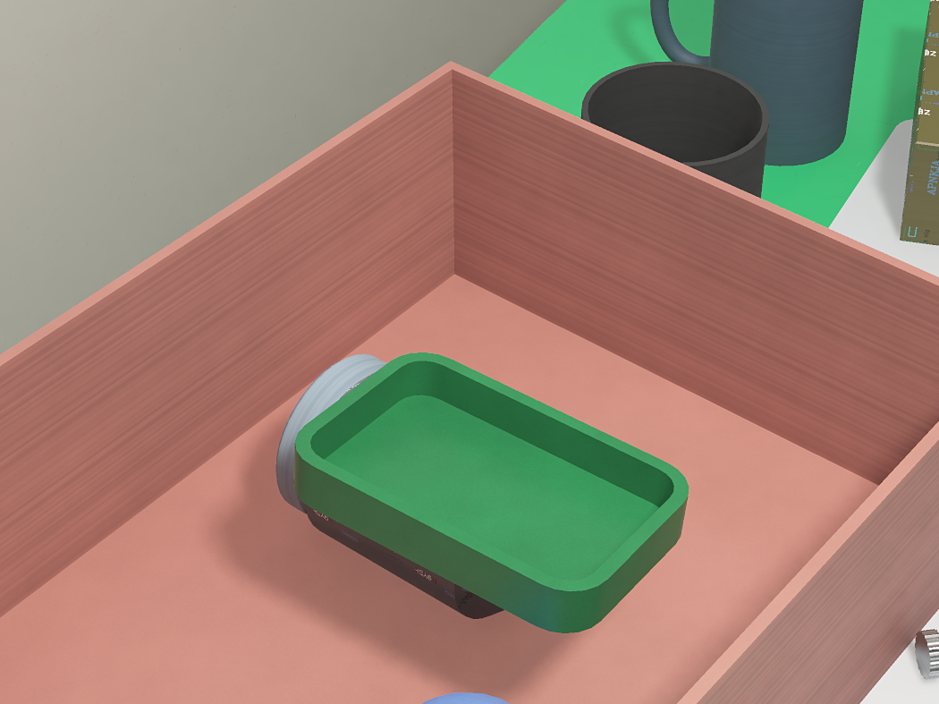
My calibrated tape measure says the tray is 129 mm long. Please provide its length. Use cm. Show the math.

Physical size ≈ 12.9 cm (from the question)
No estimate is needed, so the answer is 12.9 cm.
